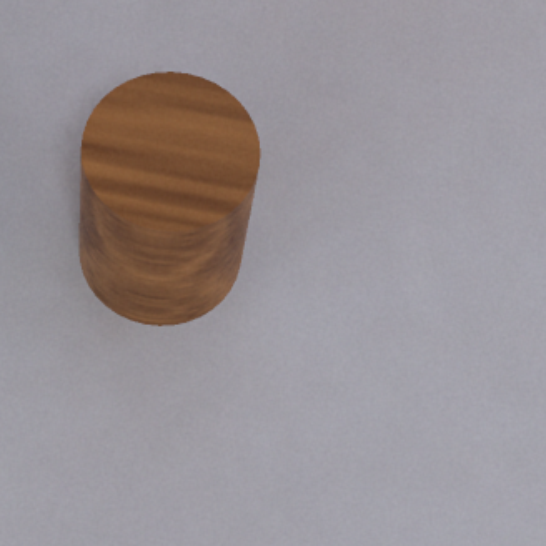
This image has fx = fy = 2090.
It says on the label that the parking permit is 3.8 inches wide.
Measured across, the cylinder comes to 1.4 inches.
